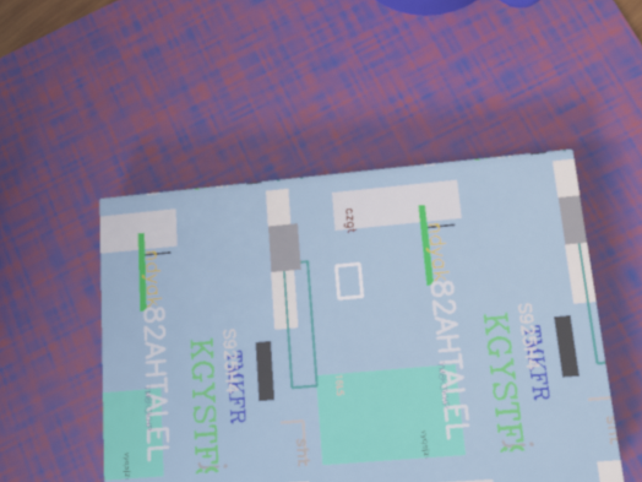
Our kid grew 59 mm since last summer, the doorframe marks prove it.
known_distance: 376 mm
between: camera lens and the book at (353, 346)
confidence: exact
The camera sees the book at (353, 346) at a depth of 376 mm.
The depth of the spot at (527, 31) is 425 mm.
